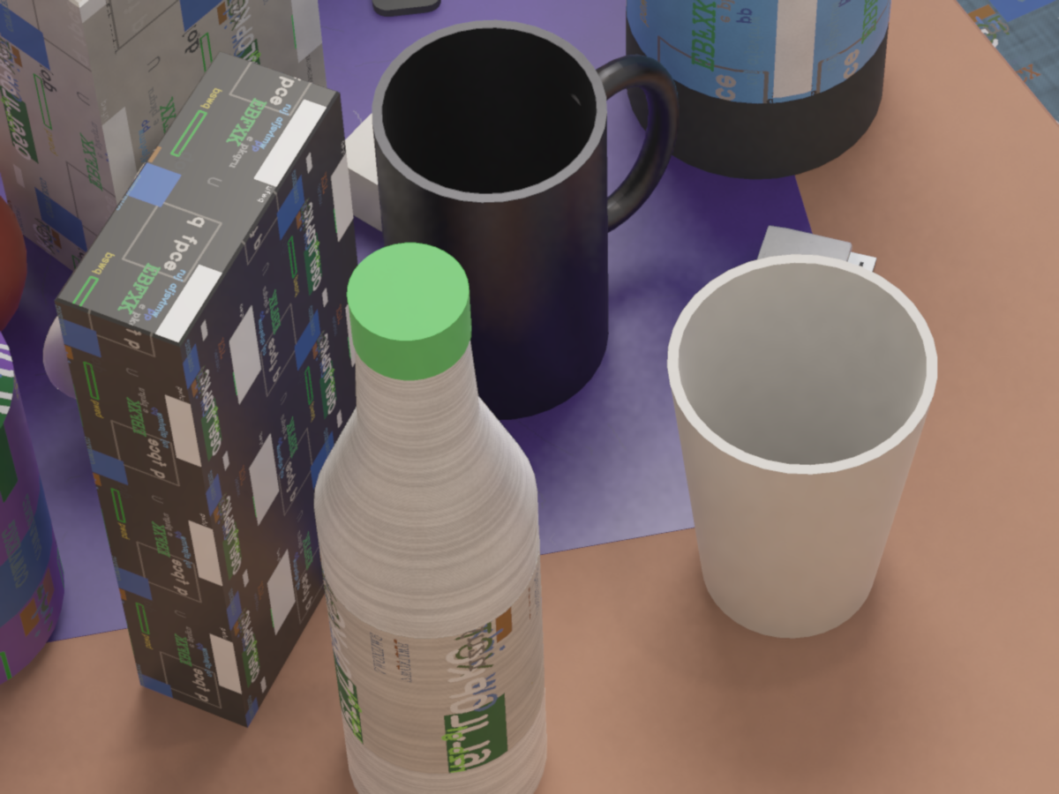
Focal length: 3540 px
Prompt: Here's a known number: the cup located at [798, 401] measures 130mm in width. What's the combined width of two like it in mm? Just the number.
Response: 260

